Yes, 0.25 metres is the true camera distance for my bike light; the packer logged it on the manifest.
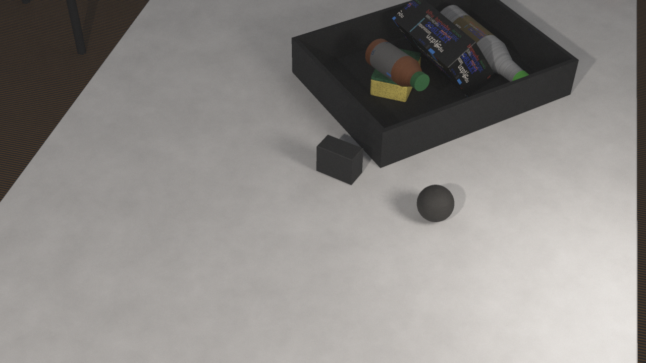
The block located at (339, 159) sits 1.41 metres from the camera.
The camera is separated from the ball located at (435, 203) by 1.33 metres.
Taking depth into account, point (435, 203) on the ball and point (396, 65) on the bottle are 0.29 metres apart.
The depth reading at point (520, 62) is 1.67 metres.
